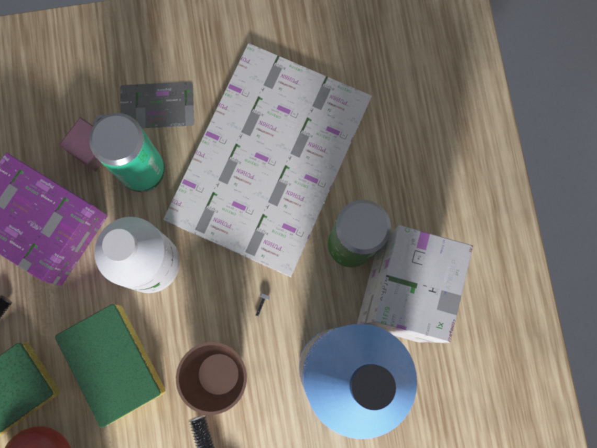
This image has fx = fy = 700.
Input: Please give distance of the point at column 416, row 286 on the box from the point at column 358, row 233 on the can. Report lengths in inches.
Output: 3 inches
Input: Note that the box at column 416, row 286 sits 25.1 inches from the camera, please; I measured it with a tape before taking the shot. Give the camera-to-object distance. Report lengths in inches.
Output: 25.1 inches
